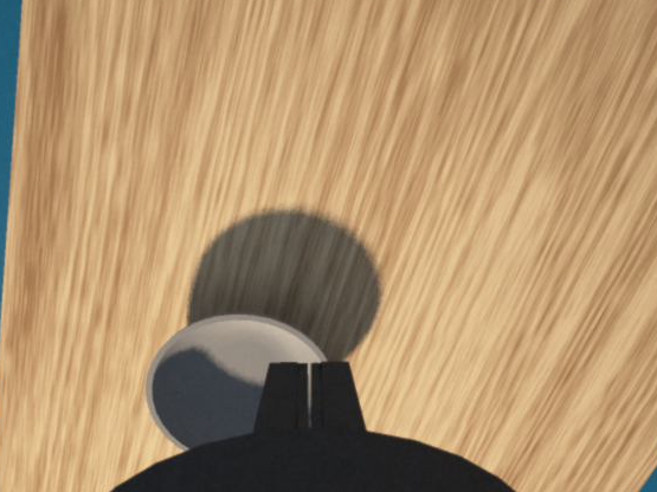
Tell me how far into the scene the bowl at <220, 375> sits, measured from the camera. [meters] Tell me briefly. It's about 0.273 m away.
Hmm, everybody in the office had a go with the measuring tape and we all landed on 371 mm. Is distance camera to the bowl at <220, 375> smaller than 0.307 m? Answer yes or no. no
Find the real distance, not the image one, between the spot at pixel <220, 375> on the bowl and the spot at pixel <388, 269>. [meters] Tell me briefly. 0.14 m
